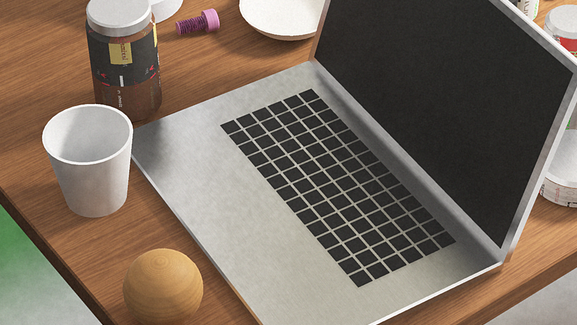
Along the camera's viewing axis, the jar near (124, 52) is 1.47 meters out.
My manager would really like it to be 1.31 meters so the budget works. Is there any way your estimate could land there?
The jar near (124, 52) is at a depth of 1.47 meters.
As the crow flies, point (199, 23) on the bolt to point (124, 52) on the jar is 0.18 meters.
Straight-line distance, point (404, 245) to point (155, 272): 0.25 meters.
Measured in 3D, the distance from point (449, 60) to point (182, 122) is 0.3 meters.
